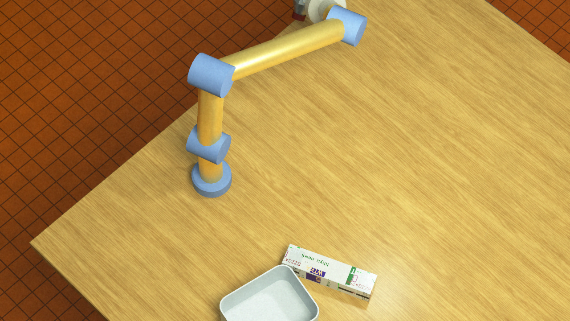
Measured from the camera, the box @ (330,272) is 2.5 m away.
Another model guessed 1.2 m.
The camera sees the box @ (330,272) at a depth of 2.5 m.
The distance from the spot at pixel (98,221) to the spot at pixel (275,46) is 0.5 m.
